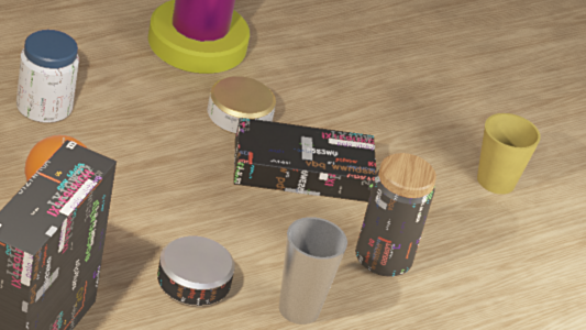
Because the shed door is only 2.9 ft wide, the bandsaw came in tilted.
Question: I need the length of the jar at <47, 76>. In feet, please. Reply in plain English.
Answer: Approximately 0.4 ft.

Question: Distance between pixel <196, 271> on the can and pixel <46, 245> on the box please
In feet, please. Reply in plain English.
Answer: Roughly 0.9 ft.

